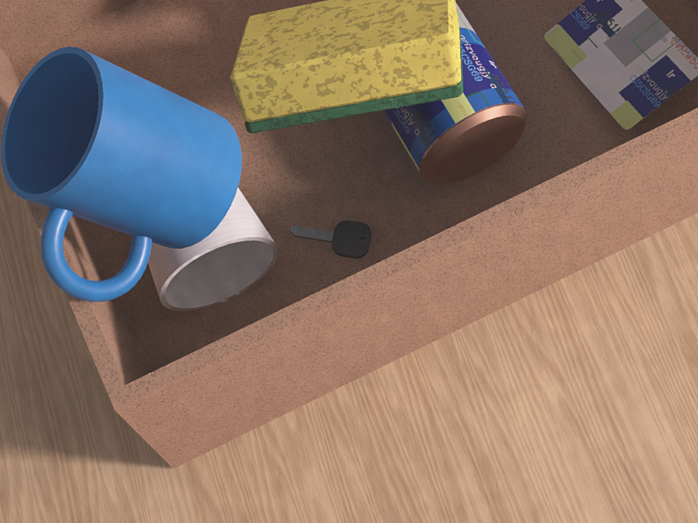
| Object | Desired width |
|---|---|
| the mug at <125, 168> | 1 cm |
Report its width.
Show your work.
Depth ≈ 53.9 cm
Edge pixels: (2, 136), (207, 235)
Span in the image = √((207 - 2)² + (235 - 136)²) = 228 px
Focal length ≈ 1140 px
Physical span = depth × span in the image / focal length = 53.9 × 228 / 1140 = 10.8 cm
